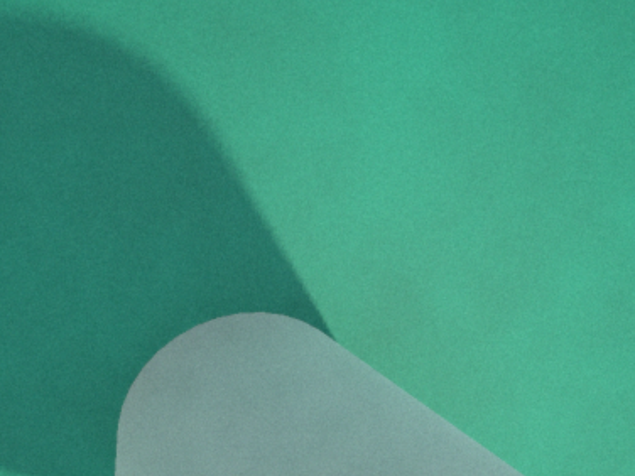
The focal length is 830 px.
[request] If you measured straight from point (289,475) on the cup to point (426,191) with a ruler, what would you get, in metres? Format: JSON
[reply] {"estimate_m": 0.088}
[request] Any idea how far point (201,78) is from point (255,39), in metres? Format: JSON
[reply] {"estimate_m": 0.012}
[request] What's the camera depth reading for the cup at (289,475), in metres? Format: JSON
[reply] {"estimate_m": 0.103}
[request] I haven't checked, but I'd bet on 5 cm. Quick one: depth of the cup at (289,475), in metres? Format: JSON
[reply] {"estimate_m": 0.103}
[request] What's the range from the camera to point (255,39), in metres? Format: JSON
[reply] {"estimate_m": 0.156}
